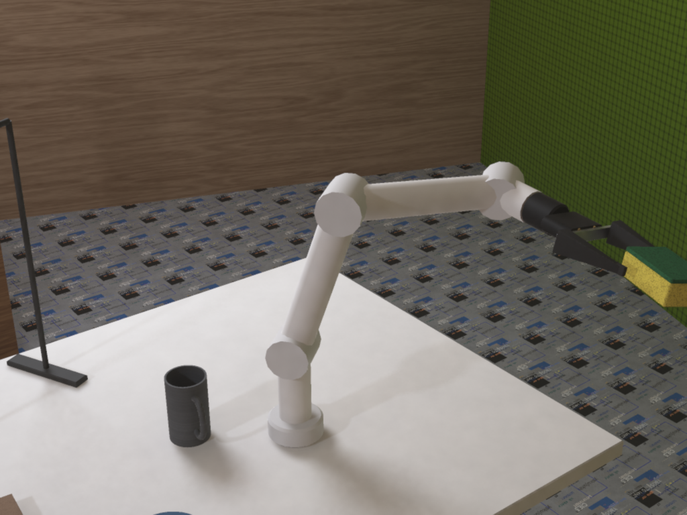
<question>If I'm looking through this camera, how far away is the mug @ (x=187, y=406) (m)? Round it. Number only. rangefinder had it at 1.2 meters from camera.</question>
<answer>1.2</answer>
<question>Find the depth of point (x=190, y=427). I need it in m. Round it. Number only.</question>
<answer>1.2</answer>
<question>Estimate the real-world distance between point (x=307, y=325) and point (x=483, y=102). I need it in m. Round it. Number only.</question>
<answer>3</answer>
